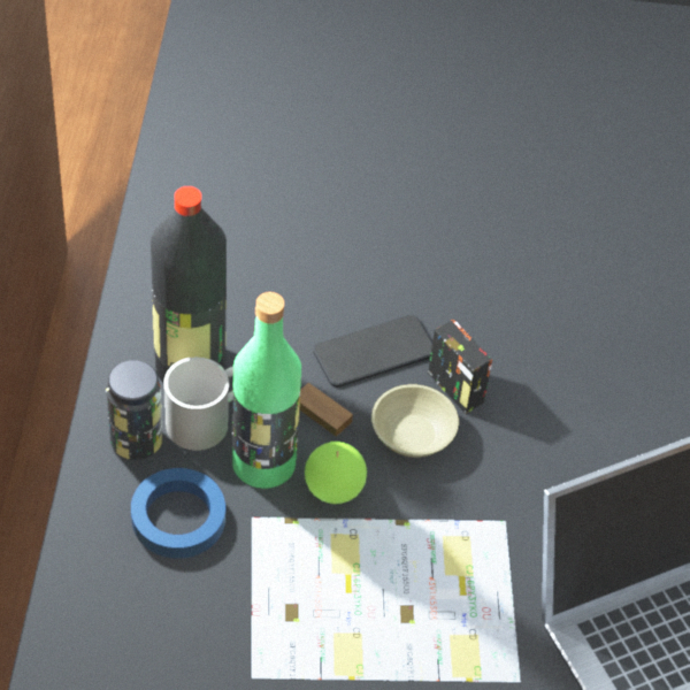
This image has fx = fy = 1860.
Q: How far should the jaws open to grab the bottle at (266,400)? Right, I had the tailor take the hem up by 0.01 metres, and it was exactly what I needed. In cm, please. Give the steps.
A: Distance from the camera: about 209.2 cm
Opposite edges: (233, 389), (299, 390)
Size in the image = sqrt((299 - 233)^2 + (390 - 389)^2) = 66 px
Physical size = distance from the camera * size in the image / focal length = 209.2 * 66 / 1860 = 7.4 cm
